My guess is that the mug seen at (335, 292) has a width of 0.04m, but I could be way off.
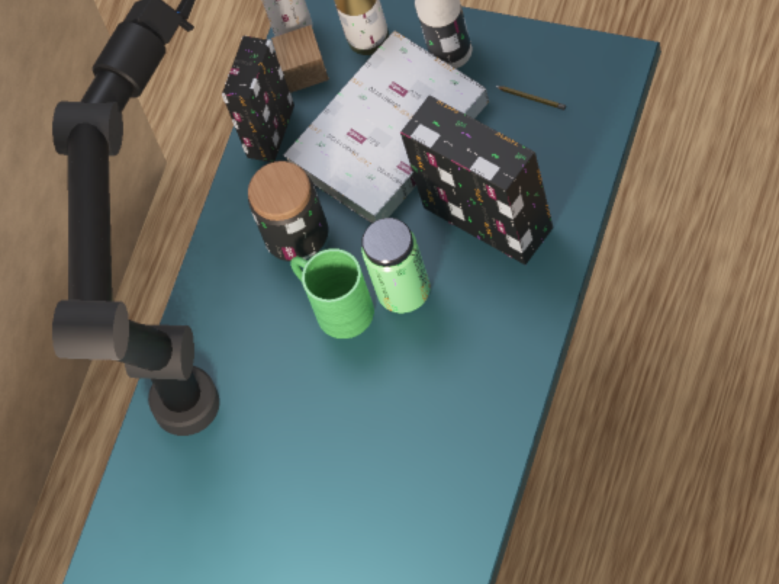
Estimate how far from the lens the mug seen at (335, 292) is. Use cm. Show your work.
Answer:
Physical span ≈ 7.1 cm
Endpoints: (310, 303), (363, 278)
Span in the image = √((363 - 310)² + (303 - 278)²) = 59 px
Focal length ≈ 3130 px
Depth = focal length · physical span / span in the image = 3130 · 7.1 / 59 = 376.7 cm
